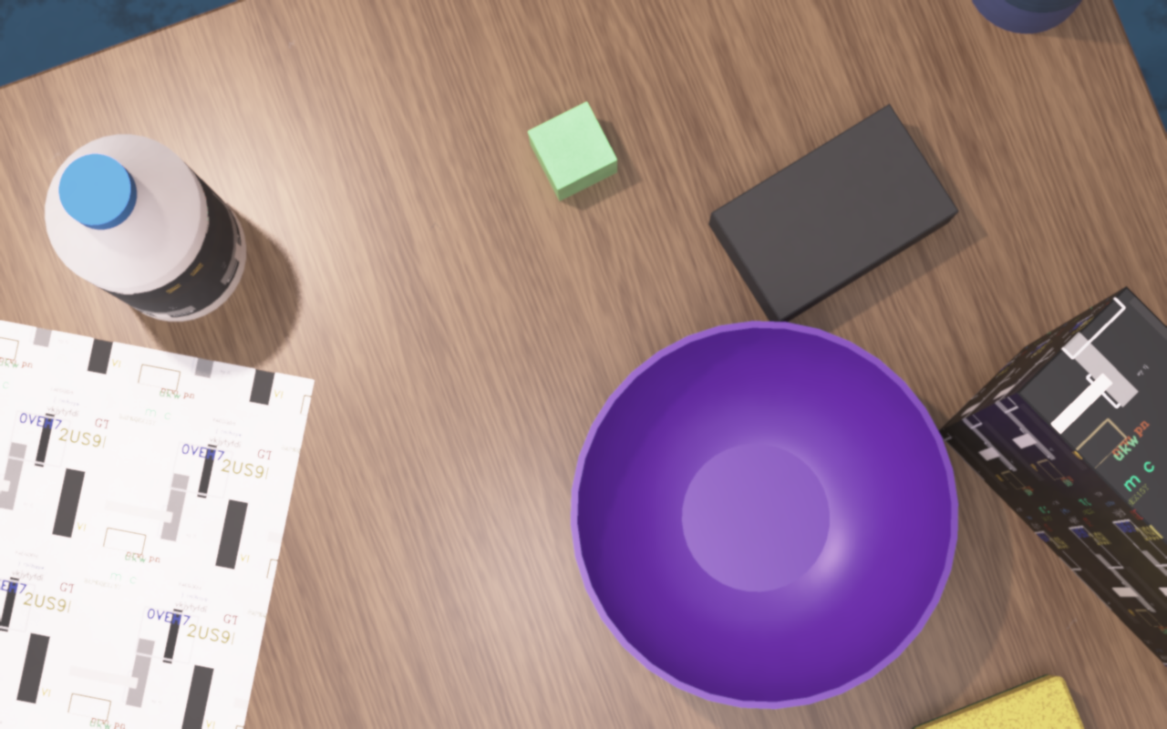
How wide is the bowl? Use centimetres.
17.6
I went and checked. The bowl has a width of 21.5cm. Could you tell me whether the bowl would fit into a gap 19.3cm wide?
No
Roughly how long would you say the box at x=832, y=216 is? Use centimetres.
12.6
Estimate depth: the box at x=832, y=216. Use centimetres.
126.8
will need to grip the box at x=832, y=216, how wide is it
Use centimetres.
7.7
